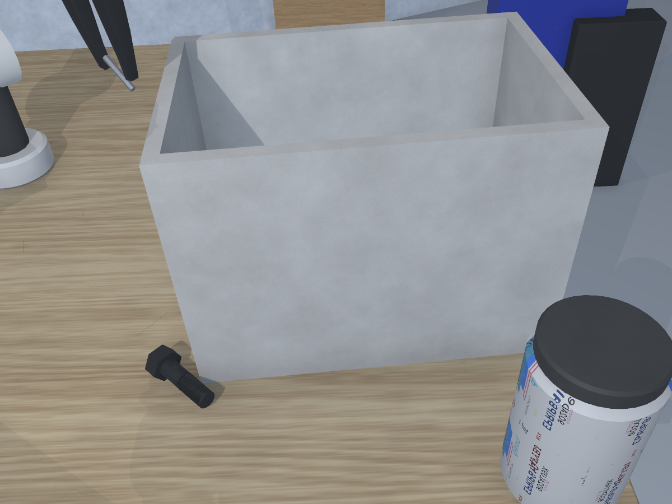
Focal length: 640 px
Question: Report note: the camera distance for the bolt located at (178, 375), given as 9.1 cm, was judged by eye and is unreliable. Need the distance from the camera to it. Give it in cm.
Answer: About 52.8 cm.

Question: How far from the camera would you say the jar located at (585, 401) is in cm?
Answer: About 35.7 cm.

